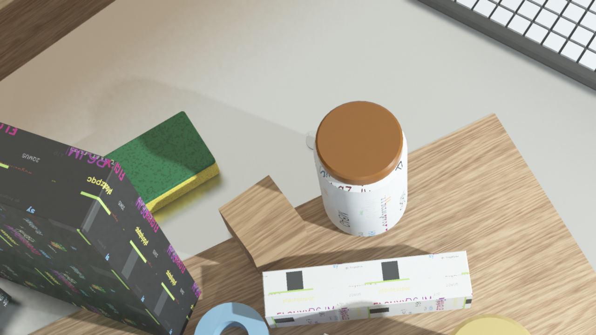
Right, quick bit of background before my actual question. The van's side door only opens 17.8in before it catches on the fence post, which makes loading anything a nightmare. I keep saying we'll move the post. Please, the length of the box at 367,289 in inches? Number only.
6.9

